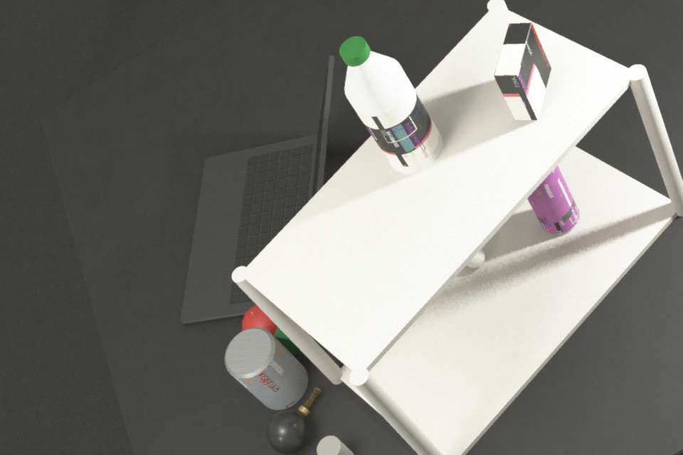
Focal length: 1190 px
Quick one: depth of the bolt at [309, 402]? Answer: The bolt at [309, 402] sits about 1.59m away.
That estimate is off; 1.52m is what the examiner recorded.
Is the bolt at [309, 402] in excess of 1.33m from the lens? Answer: yes
